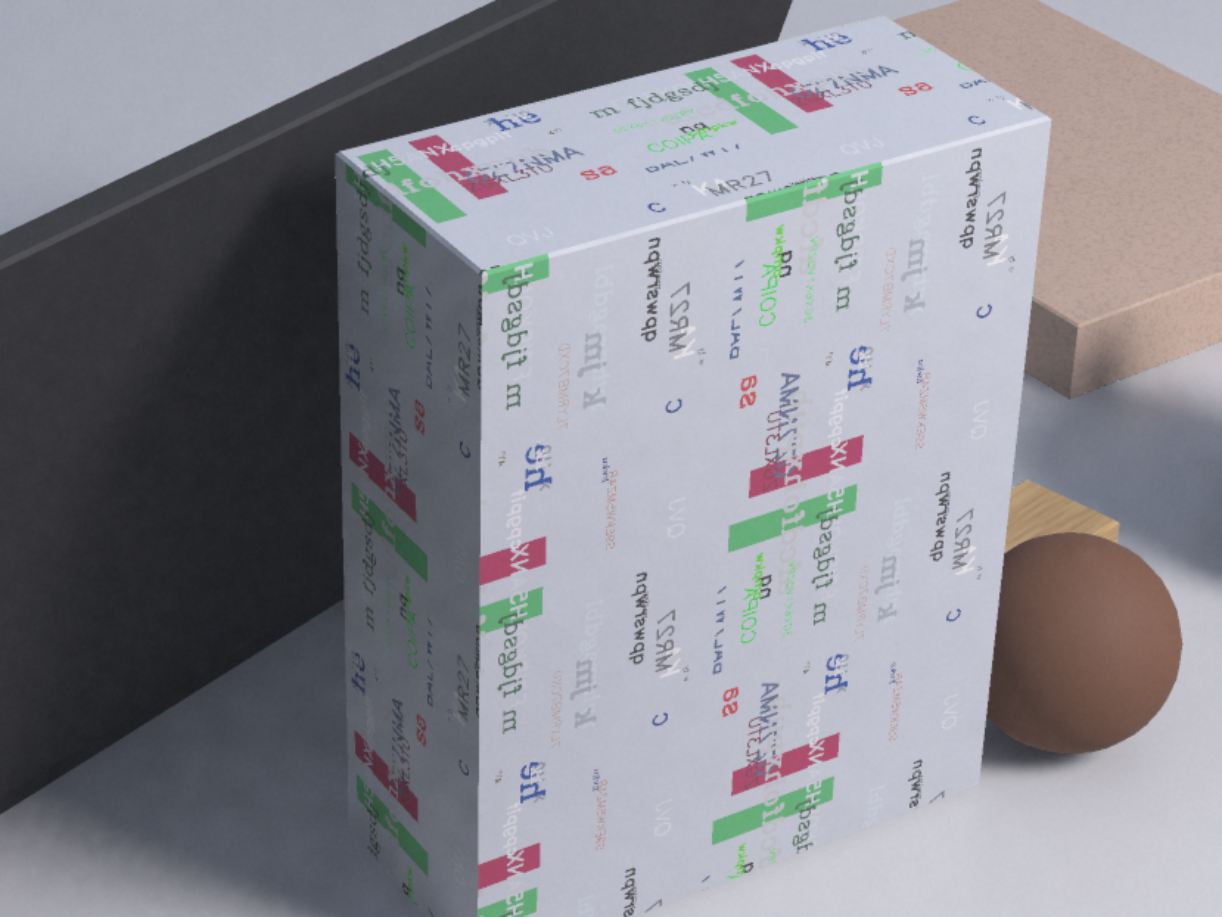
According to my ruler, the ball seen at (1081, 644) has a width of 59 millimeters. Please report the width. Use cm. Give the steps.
True span = 5.9 cm (as stated)
No estimate is needed, so the answer is 5.9 cm.
